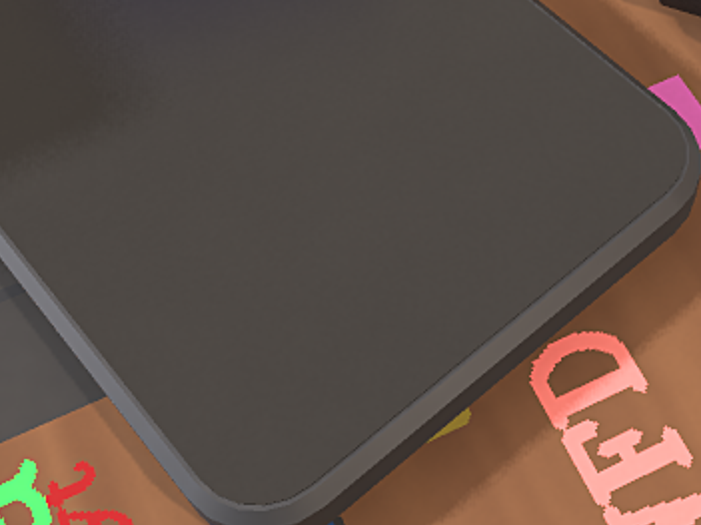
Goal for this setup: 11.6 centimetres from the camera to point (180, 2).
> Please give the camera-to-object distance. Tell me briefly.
It's about 15.7 centimetres away.
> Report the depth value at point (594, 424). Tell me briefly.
Somewhere near 13.2 centimetres.
